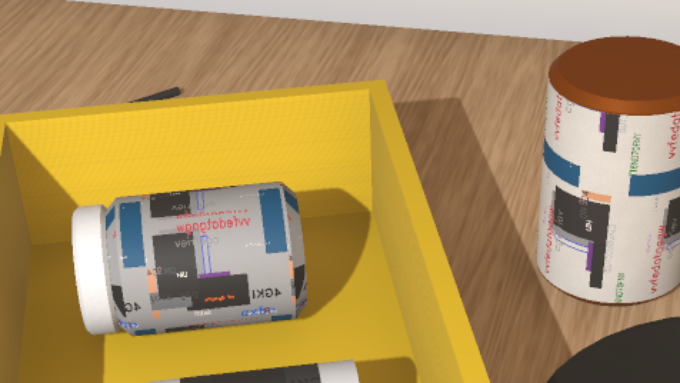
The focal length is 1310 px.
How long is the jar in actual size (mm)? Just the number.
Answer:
102
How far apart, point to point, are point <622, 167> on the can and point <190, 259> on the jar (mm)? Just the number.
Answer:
196
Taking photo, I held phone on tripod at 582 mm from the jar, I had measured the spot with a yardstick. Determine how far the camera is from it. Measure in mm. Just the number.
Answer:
582
